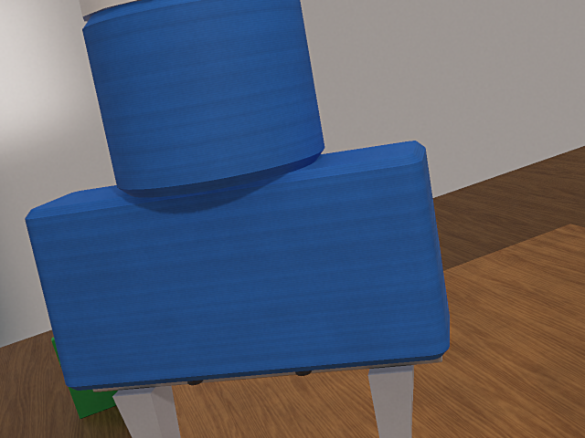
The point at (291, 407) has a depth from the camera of 76.8 cm.
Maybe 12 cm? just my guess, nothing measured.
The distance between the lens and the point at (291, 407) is 76.8 cm.
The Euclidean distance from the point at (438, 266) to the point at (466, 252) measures 360.8 cm.
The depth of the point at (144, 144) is 20.7 cm.
